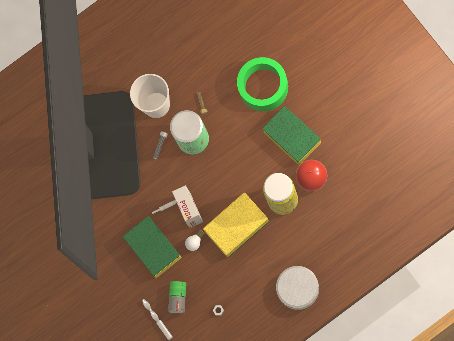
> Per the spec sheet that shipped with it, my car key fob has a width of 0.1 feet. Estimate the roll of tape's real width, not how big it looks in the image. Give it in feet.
~0.3 feet.
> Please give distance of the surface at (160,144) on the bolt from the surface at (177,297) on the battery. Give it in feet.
~1.1 feet.
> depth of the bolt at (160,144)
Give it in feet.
~12.4 feet.
